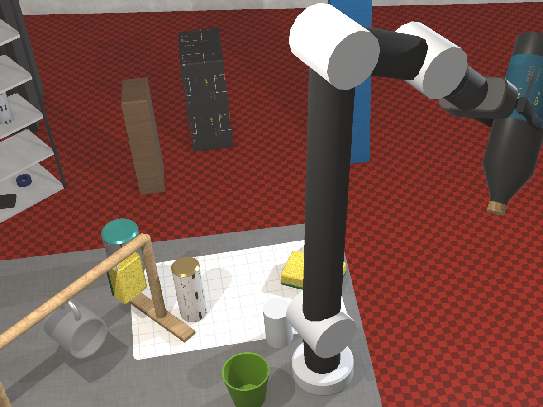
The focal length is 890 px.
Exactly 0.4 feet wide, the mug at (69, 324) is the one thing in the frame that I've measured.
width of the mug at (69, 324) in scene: 0.4 feet.
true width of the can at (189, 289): 0.2 feet.
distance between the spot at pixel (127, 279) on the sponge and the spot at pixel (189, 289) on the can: 0.5 feet.
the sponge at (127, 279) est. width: 0.3 feet.
